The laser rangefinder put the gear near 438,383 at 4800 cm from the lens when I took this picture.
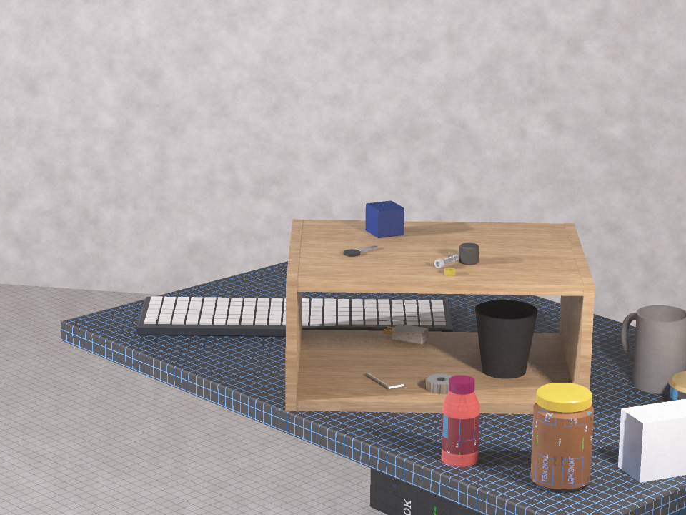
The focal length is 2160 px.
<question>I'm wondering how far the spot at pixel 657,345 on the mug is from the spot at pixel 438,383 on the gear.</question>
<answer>It comes to 29 cm.</answer>
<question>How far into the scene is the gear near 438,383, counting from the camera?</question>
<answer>About 273 cm, going by the photo. Is 4800 cm a typo?</answer>
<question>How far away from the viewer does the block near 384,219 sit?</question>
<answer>About 283 cm.</answer>
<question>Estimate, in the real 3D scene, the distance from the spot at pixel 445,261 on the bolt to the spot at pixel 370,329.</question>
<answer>Looks like 28 cm.</answer>
